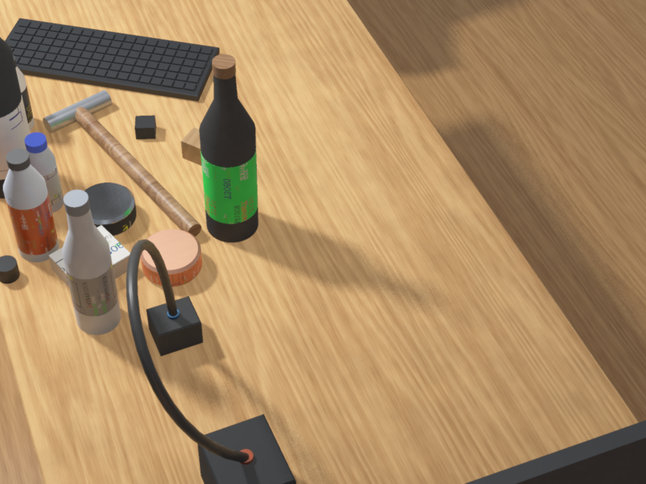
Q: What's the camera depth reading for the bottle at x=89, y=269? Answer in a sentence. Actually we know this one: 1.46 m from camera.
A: The distance between the lens and the bottle at x=89, y=269 is 1.46 m.
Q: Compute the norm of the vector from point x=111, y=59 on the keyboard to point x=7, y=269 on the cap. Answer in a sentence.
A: Going straight from point x=111, y=59 on the keyboard to point x=7, y=269 on the cap covers 0.48 m.
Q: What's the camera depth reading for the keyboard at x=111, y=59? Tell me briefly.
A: The depth of the keyboard at x=111, y=59 is 1.92 m.
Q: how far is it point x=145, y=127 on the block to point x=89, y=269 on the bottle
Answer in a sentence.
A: The 3D distance between point x=145, y=127 on the block and point x=89, y=269 on the bottle comes to 0.4 m.
